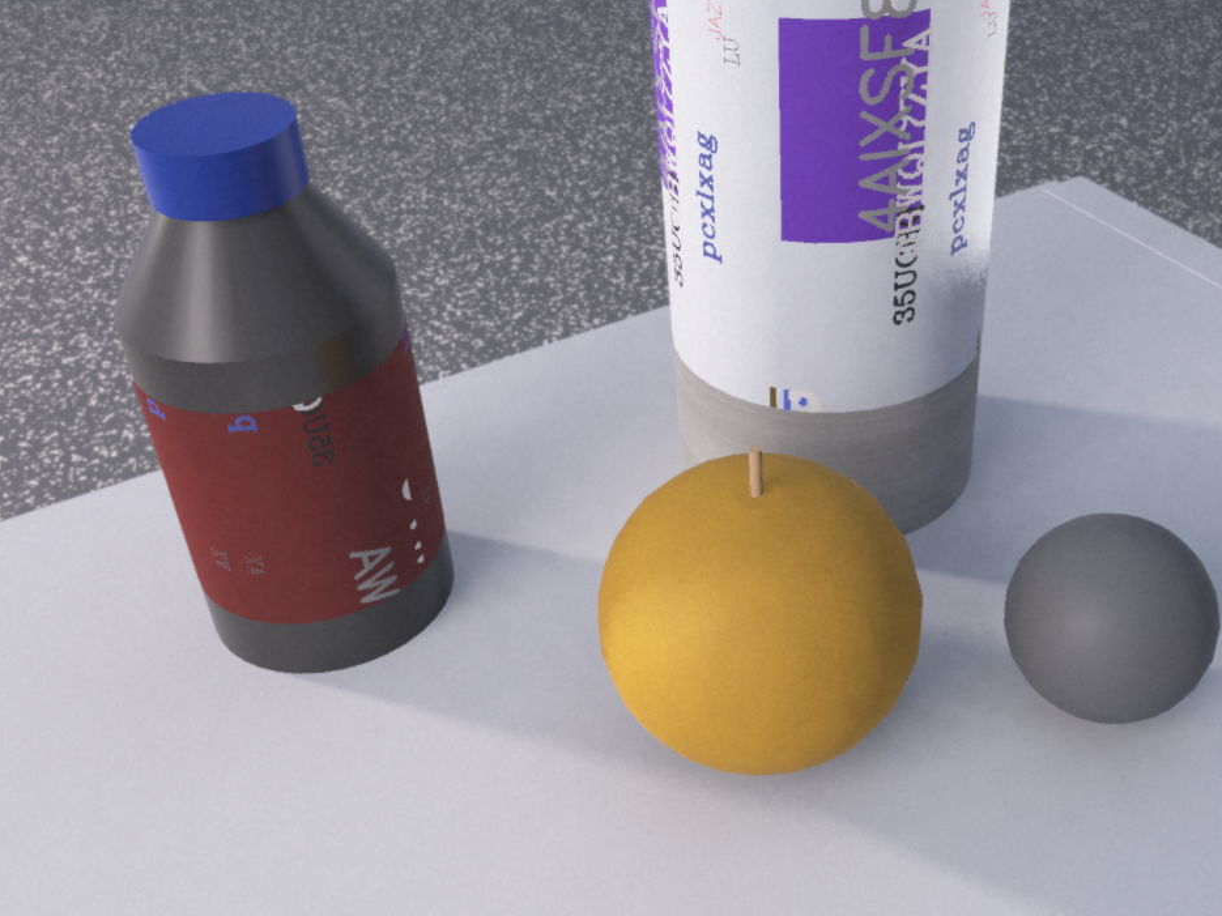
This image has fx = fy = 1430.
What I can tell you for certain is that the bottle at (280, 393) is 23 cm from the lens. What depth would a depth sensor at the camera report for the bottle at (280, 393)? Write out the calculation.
Depth ≈ 23.0 cm, as given
So the depth is 23.0 cm.
